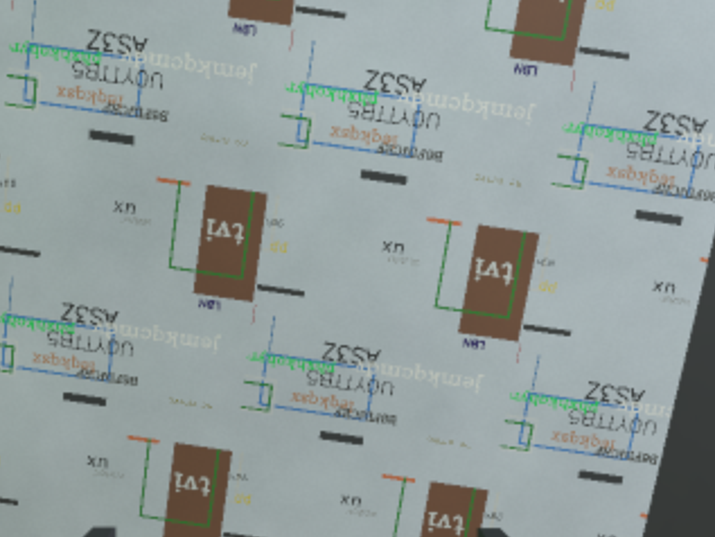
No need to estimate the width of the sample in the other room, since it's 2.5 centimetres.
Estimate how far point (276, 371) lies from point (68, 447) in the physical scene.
Around 6.7 centimetres.
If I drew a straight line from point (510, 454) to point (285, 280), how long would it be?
Around 8.4 centimetres.
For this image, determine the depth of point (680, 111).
I'd say 22.9 centimetres.
